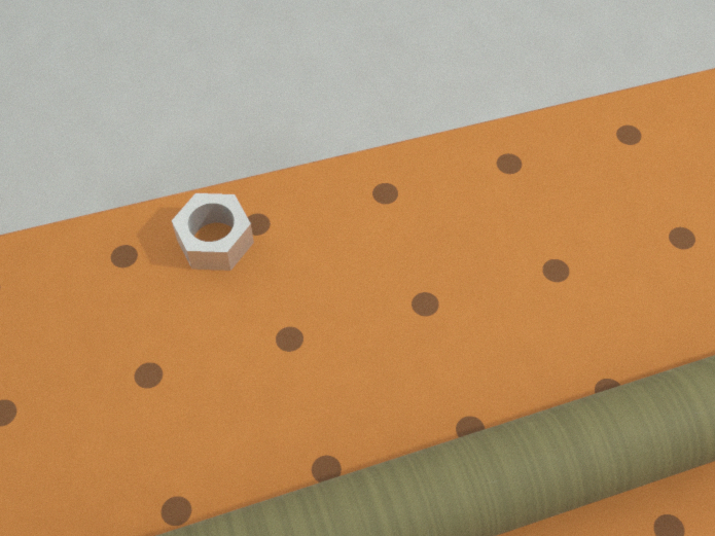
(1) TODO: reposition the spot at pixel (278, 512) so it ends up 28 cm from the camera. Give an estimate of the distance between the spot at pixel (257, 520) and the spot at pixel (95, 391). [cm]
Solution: 6.8 cm
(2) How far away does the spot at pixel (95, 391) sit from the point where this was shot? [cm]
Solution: 29.7 cm
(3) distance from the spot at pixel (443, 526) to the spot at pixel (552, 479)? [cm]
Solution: 2.8 cm
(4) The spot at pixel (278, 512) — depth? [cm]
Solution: 25.4 cm
